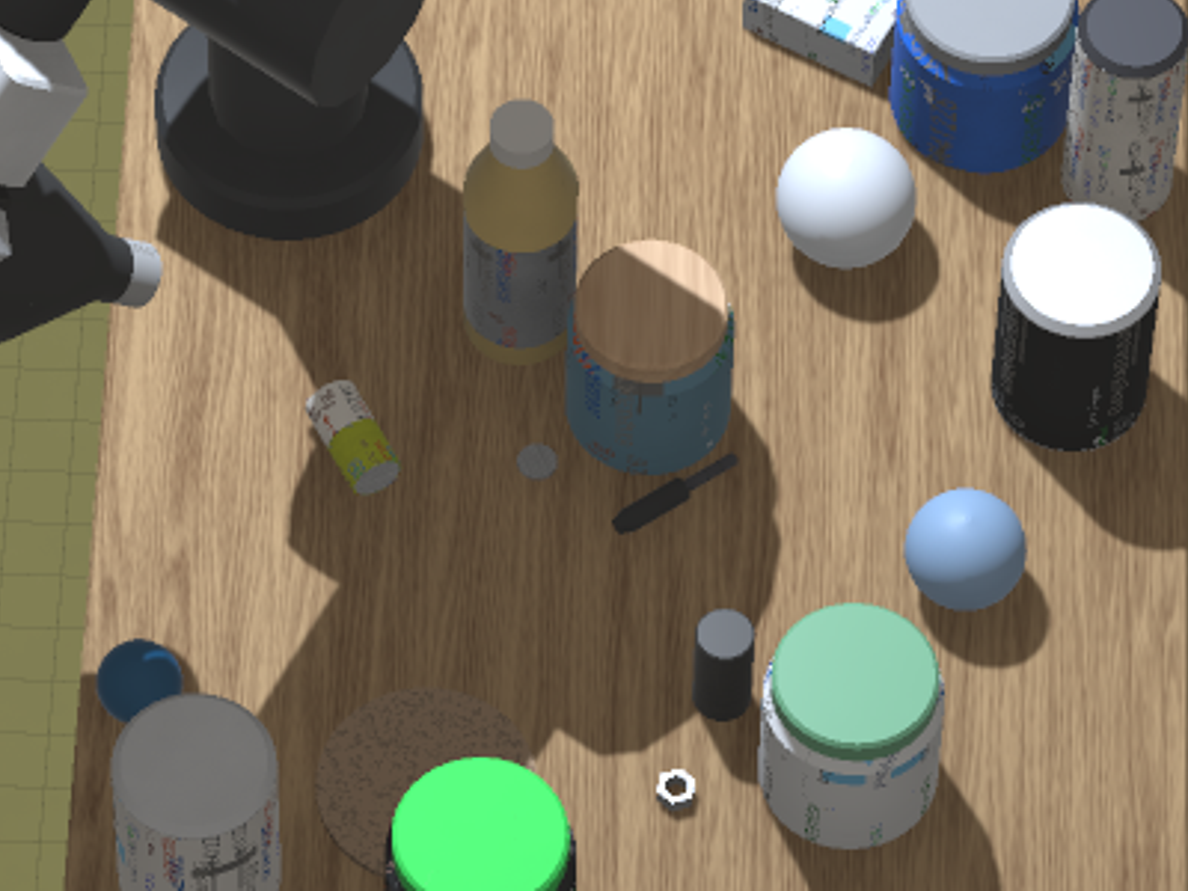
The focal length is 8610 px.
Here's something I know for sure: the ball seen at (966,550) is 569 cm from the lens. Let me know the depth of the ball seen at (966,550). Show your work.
Distance from the camera = 569.0 cm (from the question)
No estimate is needed, so the answer is 569.0 cm.
